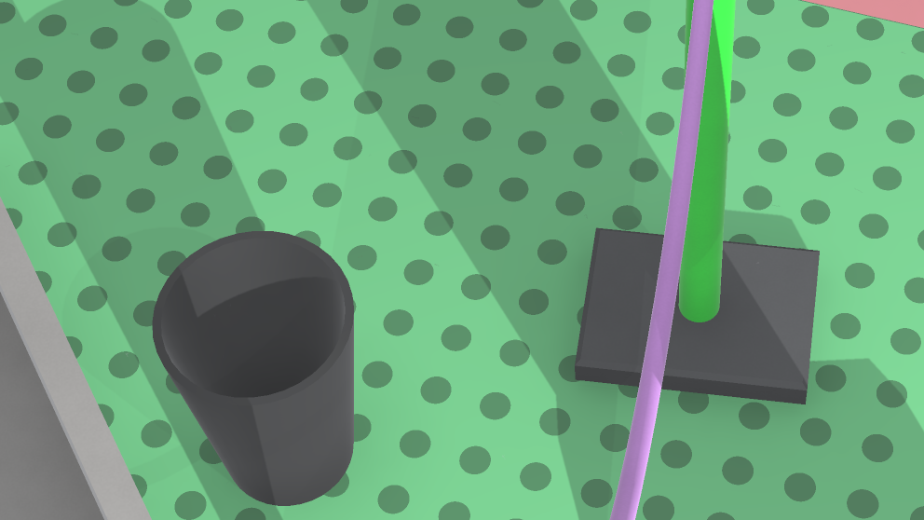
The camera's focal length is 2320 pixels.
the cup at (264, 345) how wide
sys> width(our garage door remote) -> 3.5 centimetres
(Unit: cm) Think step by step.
Distance ≈ 78.2 cm
Edges: (165, 368), (353, 368)
Size in the image = 353 - 165 = 188 px
Physical size = distance × size in the image / focal length = 78.2 × 188 / 2320 = 6.3 cm
